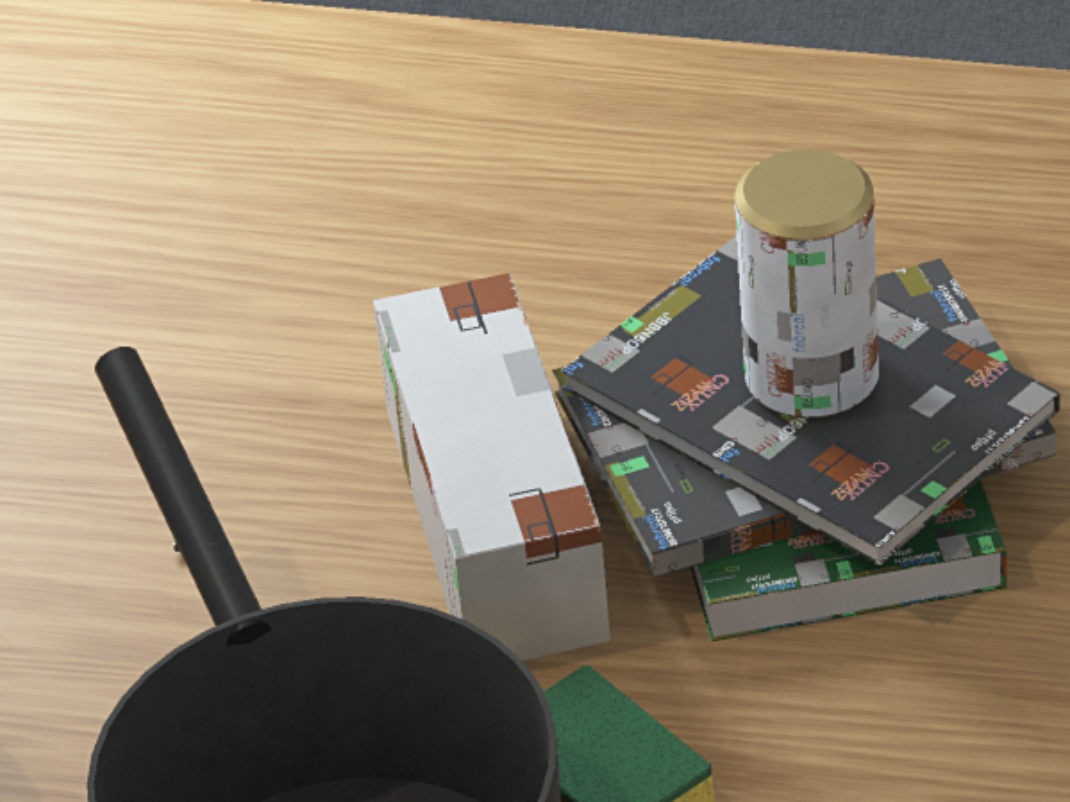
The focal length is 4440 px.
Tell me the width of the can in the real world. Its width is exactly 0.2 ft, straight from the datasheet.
0.2 ft
